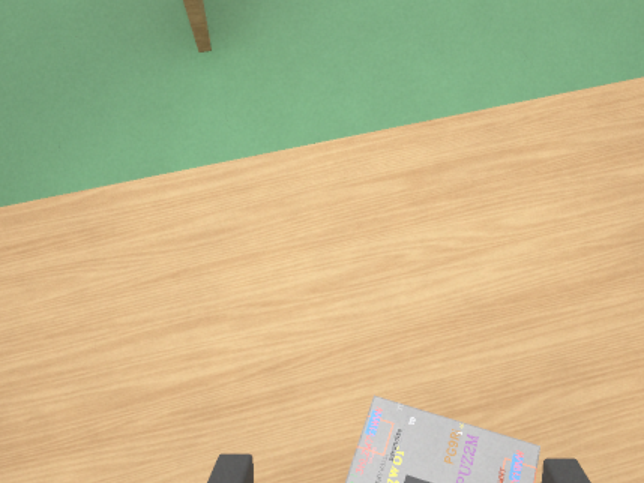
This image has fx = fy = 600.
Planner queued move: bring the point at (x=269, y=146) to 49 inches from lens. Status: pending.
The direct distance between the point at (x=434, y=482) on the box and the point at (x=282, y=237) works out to 8.4 inches.
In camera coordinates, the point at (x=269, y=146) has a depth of 53.6 inches.
